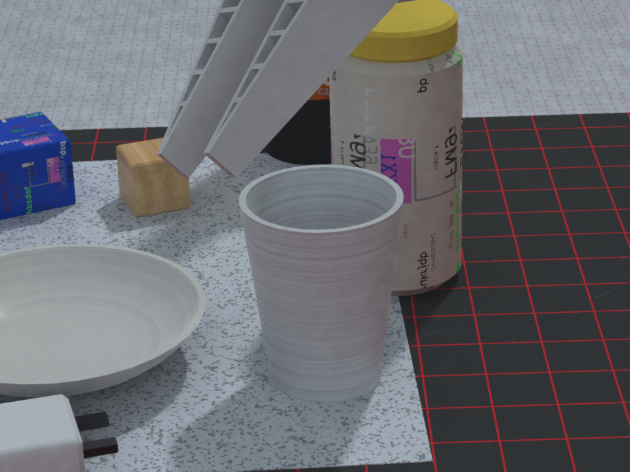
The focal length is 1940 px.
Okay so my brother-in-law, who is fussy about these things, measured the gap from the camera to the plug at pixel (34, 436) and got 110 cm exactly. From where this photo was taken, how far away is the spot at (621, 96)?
496 cm.

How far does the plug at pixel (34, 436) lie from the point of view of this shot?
110 cm.

